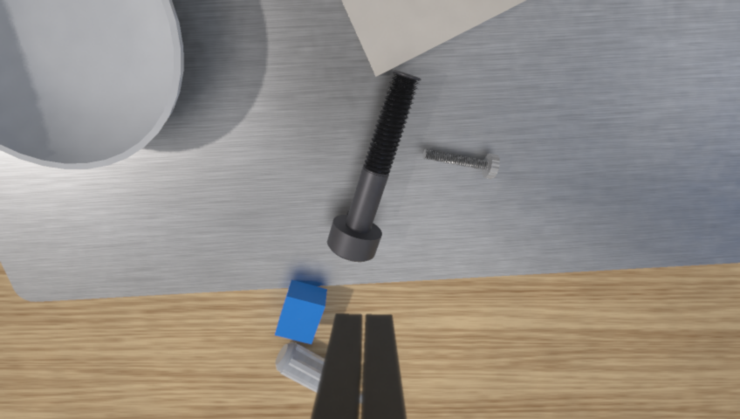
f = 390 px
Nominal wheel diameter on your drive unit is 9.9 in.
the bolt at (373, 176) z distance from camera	8.3 in
